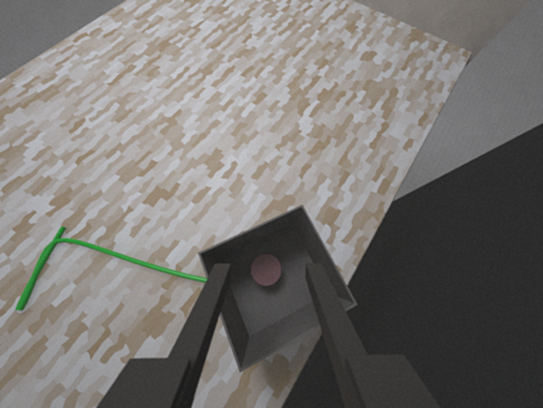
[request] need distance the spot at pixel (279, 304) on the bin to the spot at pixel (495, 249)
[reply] Looks like 43.2 centimeters.
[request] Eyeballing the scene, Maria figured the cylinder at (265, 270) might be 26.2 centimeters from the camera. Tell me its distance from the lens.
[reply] The depth is 24.4 centimeters.
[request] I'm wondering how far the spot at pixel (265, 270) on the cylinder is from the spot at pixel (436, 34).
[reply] About 61 centimeters apart.
